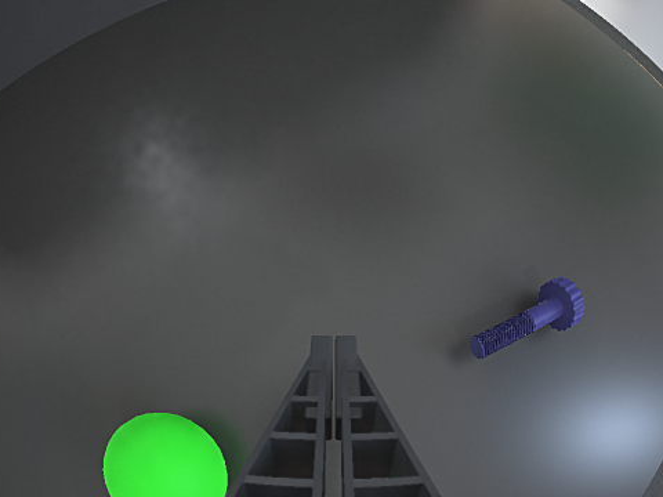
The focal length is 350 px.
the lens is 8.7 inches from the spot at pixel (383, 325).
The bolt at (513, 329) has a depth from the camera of 7.8 inches.
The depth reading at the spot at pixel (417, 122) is 11.8 inches.
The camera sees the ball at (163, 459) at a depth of 4.9 inches.
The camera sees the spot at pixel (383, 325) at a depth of 8.7 inches.
